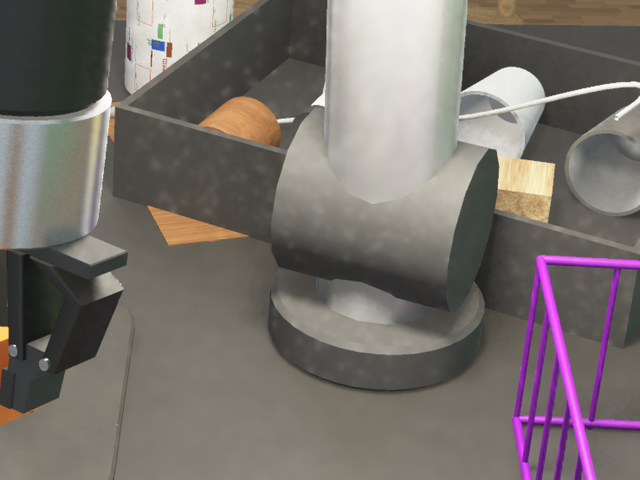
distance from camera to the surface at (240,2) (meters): 2.928
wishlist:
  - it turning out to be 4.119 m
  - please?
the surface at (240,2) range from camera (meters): 2.928
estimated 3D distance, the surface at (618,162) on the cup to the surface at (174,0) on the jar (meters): 0.373
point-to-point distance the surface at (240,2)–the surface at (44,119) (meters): 2.274
